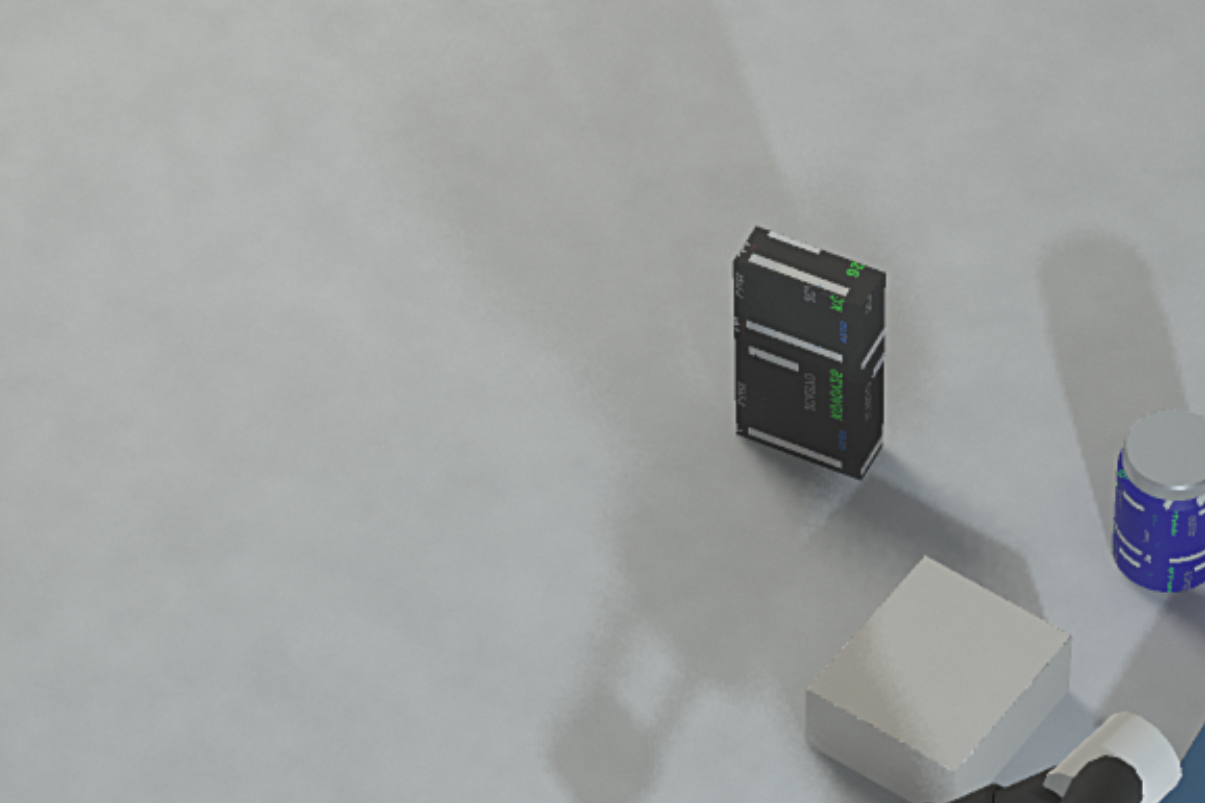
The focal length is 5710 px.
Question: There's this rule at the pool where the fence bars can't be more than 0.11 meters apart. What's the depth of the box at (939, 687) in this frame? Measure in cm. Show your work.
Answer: Real size ~ 13.0 cm
Edges: (864, 625), (1014, 753)
Size in the image = sqrt((1014 - 864)**2 + (753 - 625)**2) = 197 px
Distance = focal length * real size / size in the image = 5710 * 13.0 / 197 = 376.8 cm
